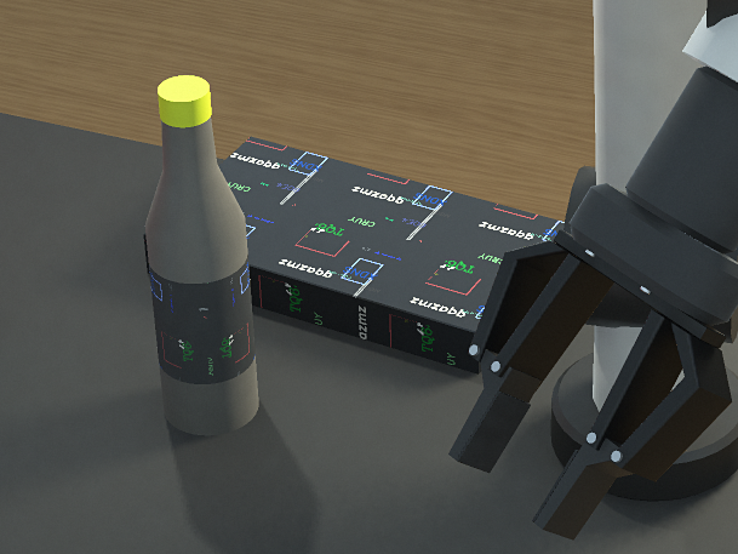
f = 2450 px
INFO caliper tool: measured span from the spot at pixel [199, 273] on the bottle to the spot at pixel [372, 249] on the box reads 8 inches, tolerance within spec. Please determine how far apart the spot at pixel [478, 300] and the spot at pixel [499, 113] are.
63.2 inches
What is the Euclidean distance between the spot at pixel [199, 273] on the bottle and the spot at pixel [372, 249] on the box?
Based on your figure, 8 inches.
